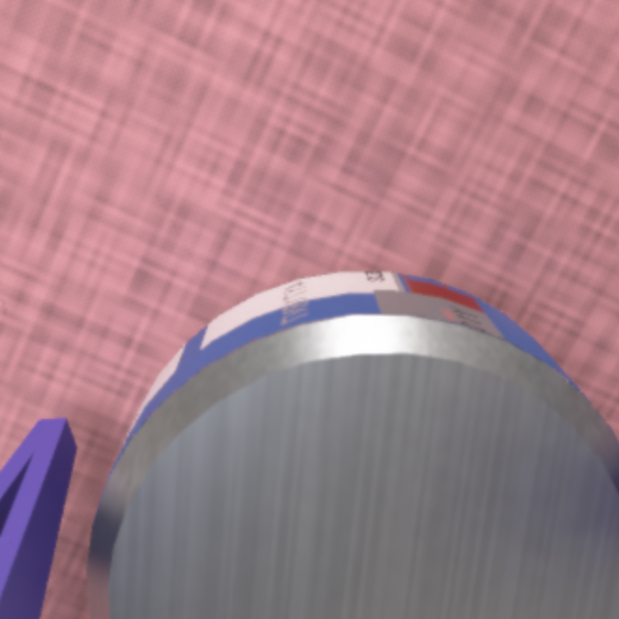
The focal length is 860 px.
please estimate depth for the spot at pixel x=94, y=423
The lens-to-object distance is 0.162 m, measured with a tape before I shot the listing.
0.162 m
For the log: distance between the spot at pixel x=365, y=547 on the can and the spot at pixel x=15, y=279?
approx. 0.077 m
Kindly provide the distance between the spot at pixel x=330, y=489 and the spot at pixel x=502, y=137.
approx. 0.068 m
